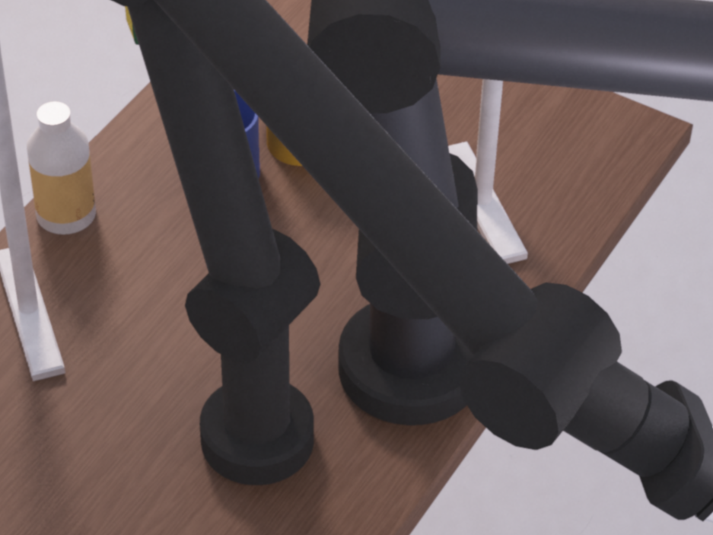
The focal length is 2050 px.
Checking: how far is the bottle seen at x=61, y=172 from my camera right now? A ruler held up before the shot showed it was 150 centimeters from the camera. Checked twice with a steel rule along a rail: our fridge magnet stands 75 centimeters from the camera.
150 centimeters.
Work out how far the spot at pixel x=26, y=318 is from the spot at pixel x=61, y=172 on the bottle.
11 centimeters.
